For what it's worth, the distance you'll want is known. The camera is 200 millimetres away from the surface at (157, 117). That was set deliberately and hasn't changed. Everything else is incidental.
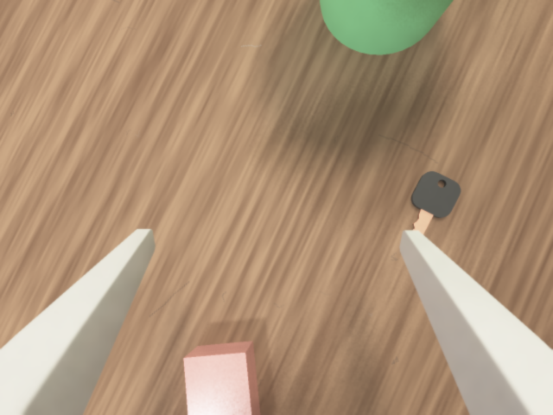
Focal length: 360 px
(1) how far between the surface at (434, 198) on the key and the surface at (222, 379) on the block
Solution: I get 130 millimetres.
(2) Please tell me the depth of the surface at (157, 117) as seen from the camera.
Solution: That's given as 200 millimetres.
